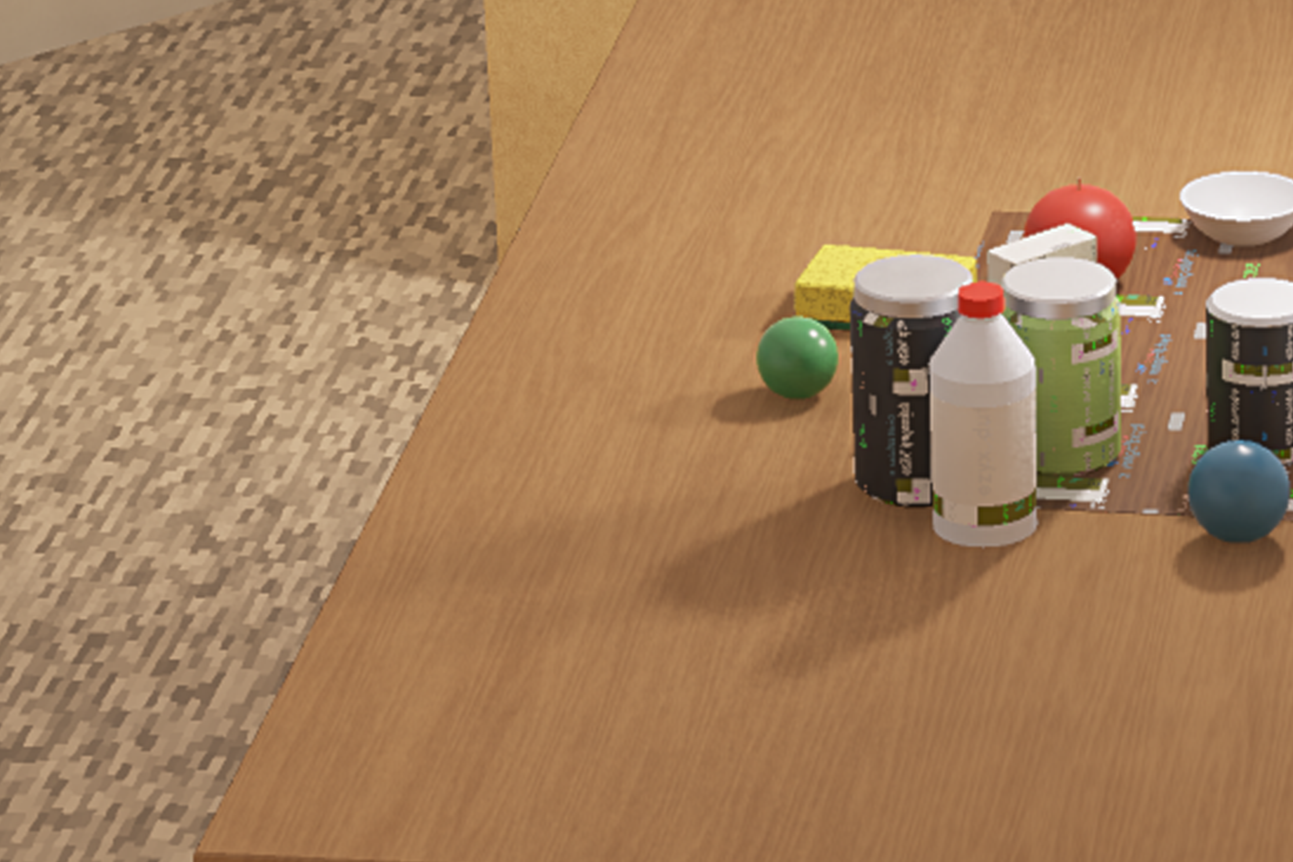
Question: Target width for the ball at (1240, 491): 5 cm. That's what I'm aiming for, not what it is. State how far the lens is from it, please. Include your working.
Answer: Physical size ≈ 6.4 cm
Edge pixels: (1203, 456), (1273, 526)
Size in pixels = √((1273 - 1203)² + (526 - 456)²) = 99 px
Focal length ≈ 5970 px
Depth = focal length × physical size / size in pixels = 5970 × 6.4 / 99 = 385.9 cm
